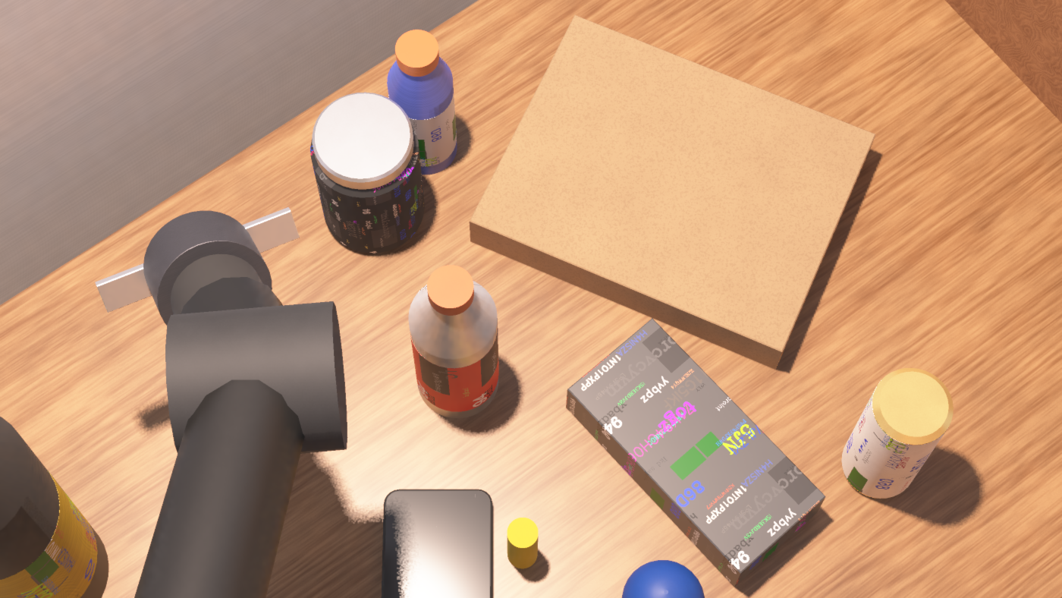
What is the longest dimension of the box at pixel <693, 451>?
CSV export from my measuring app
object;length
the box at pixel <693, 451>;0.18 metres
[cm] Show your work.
Physical span = 18.0 cm (your figure)
There's nothing to calculate: the length is 18.0 cm.
